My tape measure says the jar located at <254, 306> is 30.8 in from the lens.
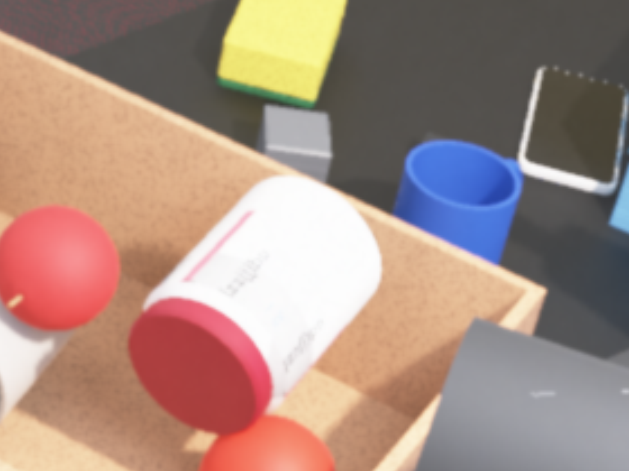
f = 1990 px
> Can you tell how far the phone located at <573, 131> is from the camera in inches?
roughly 45 in
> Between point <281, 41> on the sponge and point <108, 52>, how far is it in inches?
roughly 3.9 in
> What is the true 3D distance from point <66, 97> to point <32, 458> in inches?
roughly 7 in
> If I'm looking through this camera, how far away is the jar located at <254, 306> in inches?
30.8 in
